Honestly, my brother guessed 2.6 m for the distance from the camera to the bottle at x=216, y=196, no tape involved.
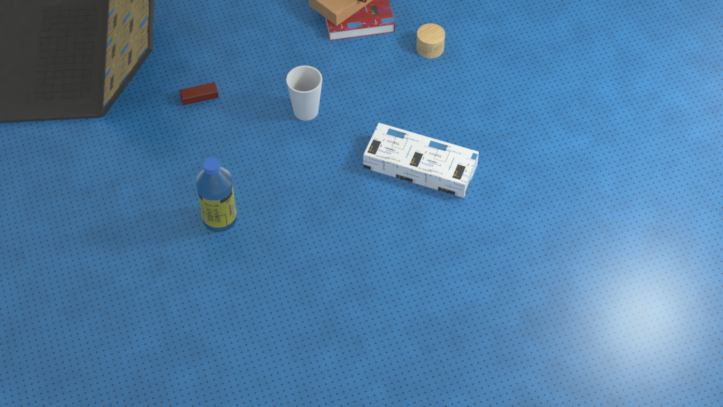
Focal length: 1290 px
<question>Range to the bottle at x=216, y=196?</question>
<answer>Relative to the camera, the bottle at x=216, y=196 sits at a depth of 2.34 m.</answer>
